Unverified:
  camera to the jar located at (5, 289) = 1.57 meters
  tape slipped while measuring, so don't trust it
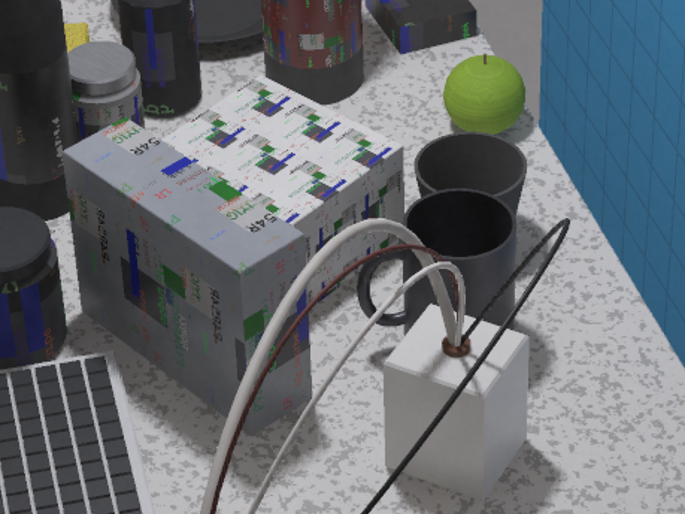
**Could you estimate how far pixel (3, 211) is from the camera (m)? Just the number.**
1.87

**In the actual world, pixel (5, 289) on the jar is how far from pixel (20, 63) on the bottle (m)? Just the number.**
0.2

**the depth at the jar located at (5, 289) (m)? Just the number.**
1.83

